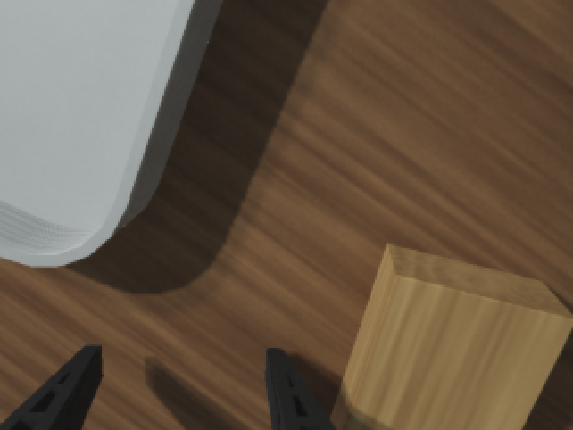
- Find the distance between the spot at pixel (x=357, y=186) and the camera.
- about 124 mm
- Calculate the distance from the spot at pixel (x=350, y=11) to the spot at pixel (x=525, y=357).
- about 83 mm
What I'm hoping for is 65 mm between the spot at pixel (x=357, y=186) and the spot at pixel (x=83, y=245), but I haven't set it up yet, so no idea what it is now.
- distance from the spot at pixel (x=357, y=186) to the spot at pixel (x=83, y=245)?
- about 67 mm
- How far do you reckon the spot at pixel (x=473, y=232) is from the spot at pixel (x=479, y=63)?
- about 39 mm
